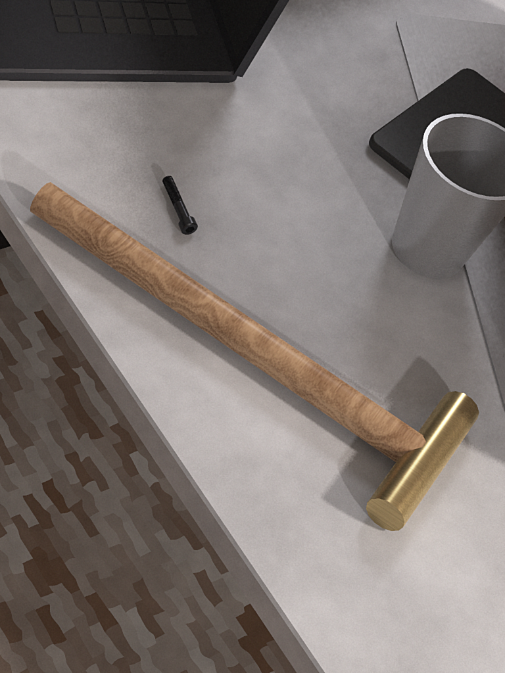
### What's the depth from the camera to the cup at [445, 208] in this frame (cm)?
98.4 cm.

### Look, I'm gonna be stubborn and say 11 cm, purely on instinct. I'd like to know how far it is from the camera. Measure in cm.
98.4 cm.

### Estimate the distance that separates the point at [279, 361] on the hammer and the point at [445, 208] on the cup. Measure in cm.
16 cm.

